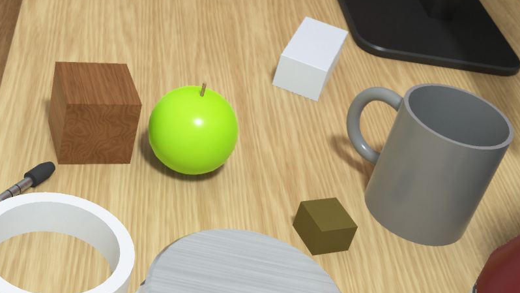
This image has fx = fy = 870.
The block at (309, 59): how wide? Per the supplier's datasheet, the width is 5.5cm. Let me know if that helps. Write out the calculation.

Actual size = 5.5 cm, as given
No estimate is needed, so the answer is 5.5 cm.
